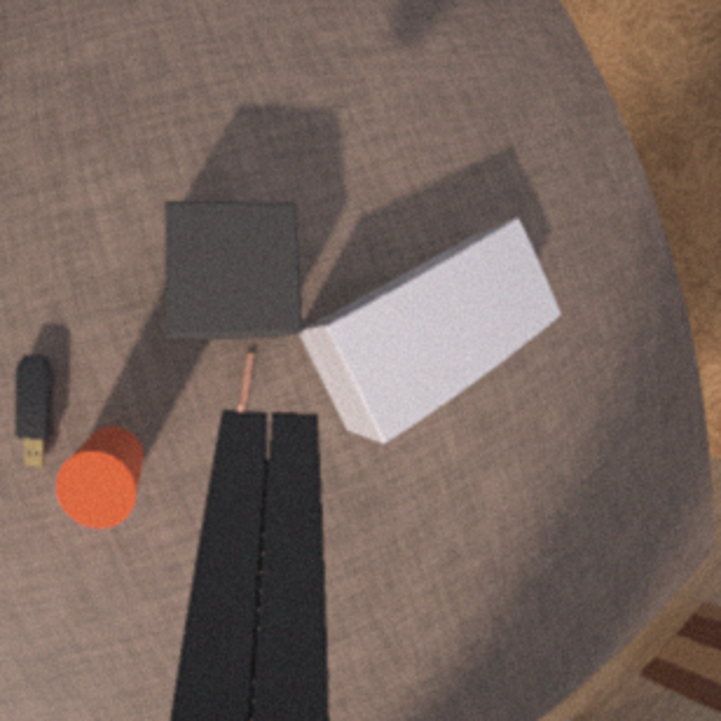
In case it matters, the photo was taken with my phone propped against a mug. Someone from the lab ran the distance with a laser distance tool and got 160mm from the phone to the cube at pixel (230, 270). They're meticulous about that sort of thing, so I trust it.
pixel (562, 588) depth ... 286mm
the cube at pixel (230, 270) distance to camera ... 160mm
